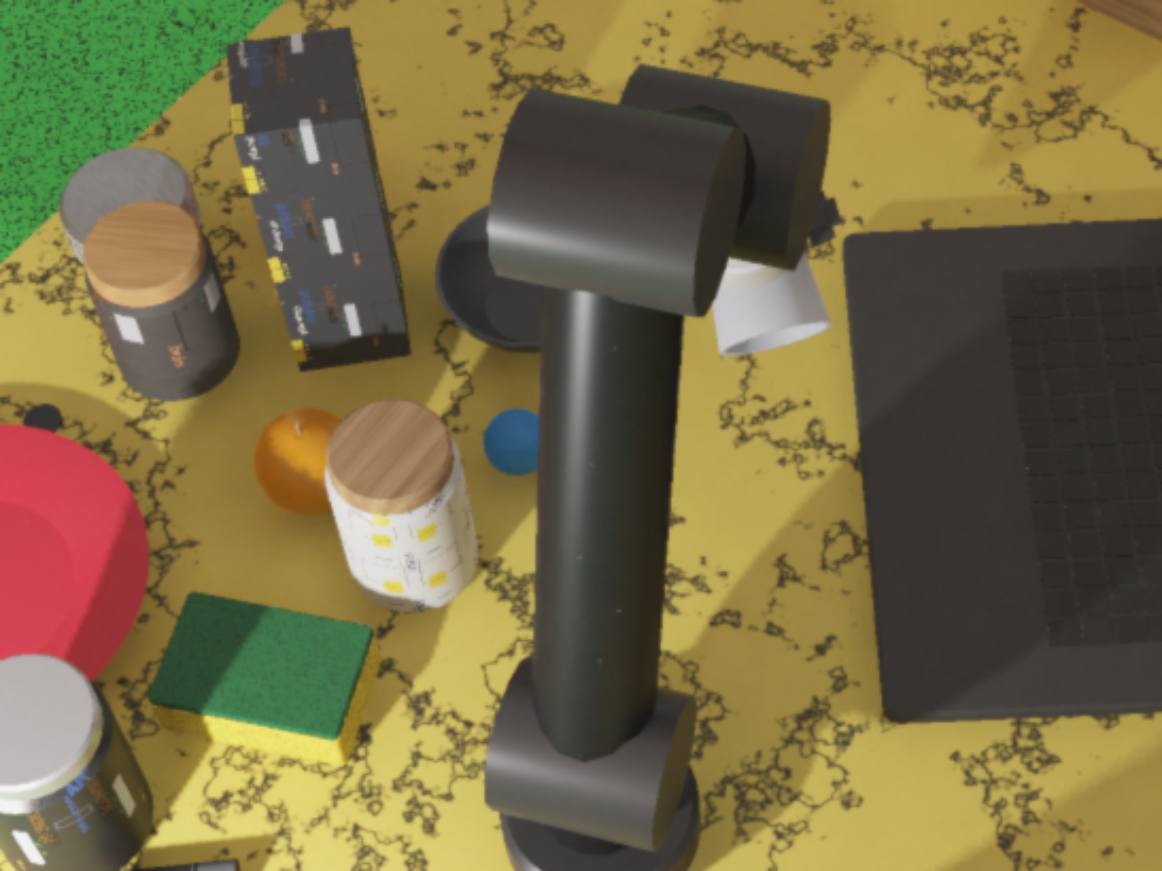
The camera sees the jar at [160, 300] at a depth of 1.38 m.
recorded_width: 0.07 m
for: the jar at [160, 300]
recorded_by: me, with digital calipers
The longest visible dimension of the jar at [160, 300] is 0.12 m.
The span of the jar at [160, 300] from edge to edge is 0.07 m.
